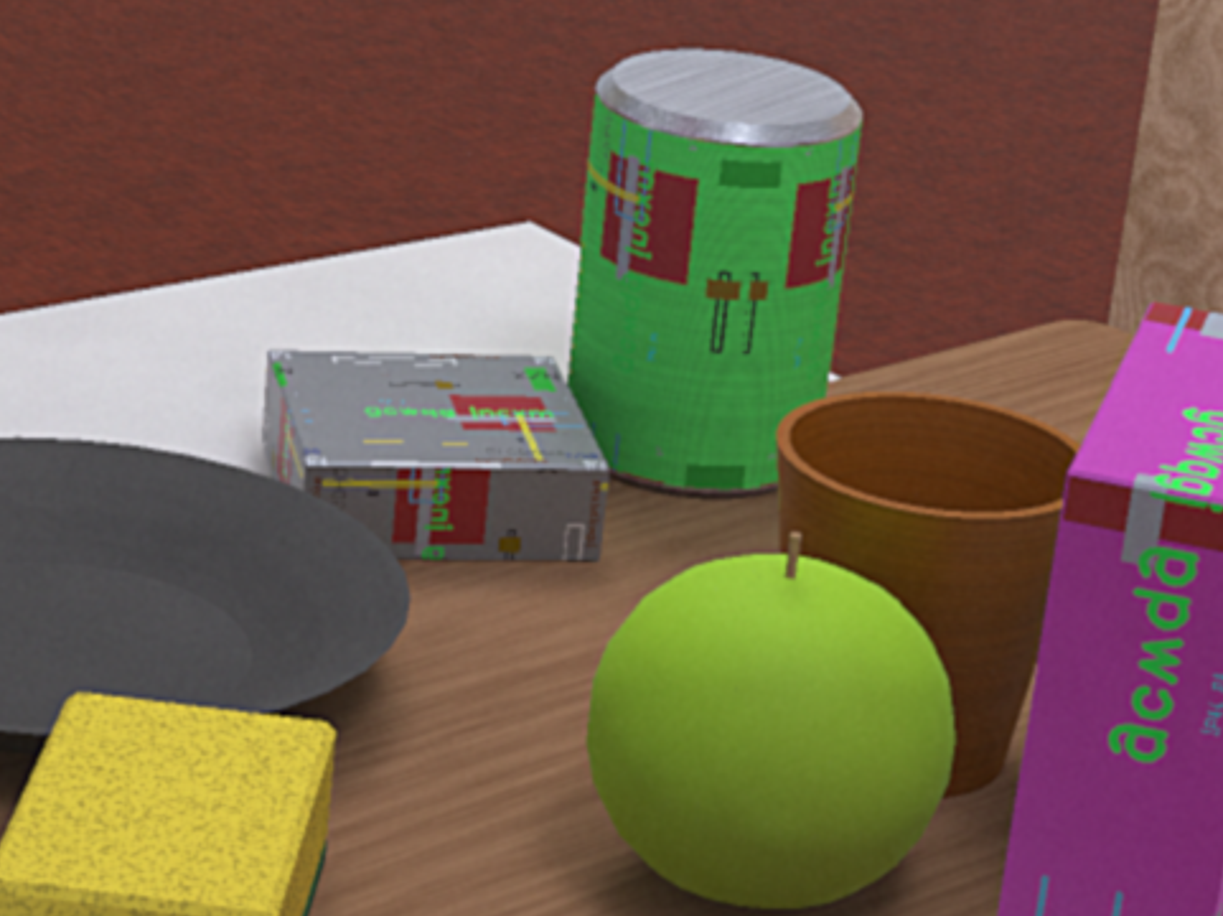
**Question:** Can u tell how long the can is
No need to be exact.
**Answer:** 0.12 m

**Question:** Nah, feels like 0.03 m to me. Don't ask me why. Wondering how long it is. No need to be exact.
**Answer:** 0.12 m

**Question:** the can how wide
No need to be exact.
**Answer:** 0.07 m

